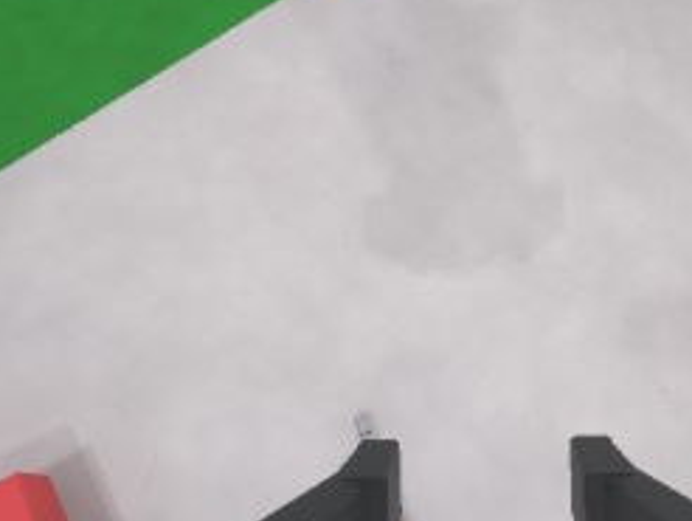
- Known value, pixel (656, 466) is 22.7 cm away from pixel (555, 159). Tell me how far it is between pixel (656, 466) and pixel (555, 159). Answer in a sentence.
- The answer is 22.7 cm.
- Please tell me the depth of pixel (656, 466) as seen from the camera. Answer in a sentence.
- It's 36.4 cm away.
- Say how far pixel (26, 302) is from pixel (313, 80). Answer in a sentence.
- It comes to 23 cm.
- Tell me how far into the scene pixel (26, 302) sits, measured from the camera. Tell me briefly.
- Depth: 39.9 cm.
